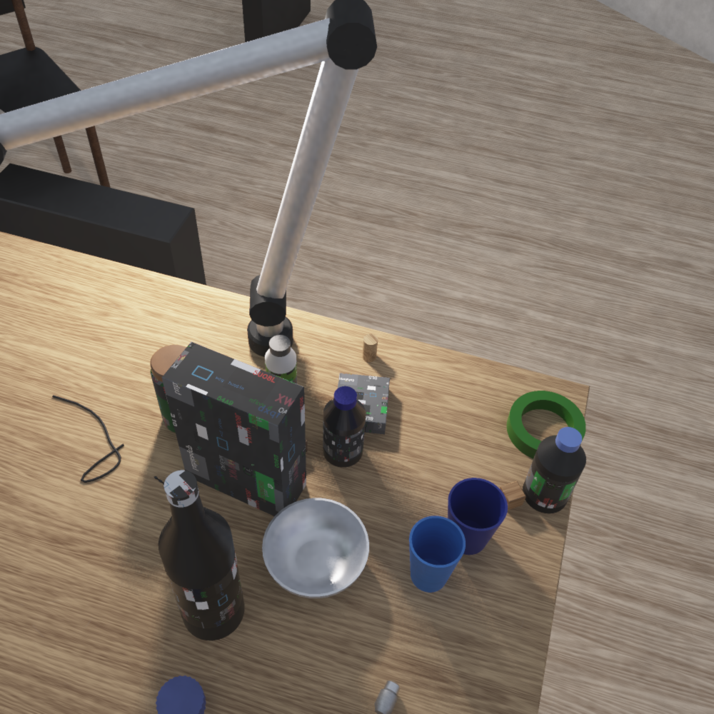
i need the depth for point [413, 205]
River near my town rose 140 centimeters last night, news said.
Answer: 271.5 centimeters
